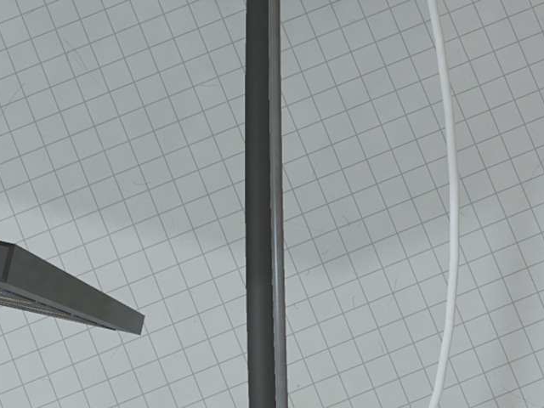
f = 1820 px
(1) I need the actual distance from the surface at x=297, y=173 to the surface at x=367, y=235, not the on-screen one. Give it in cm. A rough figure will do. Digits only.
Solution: 4
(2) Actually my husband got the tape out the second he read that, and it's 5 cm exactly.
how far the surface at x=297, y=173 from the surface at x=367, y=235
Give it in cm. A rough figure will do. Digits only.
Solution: 5
